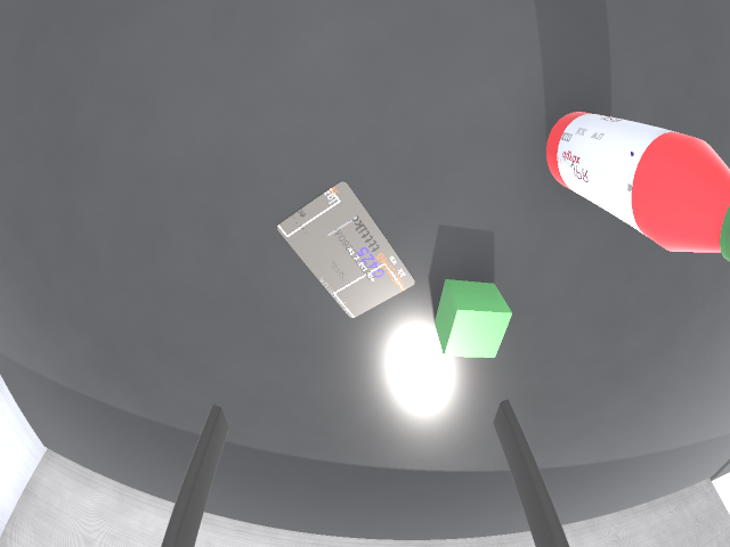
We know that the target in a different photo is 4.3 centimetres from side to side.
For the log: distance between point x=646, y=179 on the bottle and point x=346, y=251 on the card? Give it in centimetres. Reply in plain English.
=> 17.6 cm or so.
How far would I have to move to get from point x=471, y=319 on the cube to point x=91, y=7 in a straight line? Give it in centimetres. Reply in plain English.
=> Just about 33.6 cm.
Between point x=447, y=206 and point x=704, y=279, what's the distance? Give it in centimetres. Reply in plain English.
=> About 30.3 cm apart.
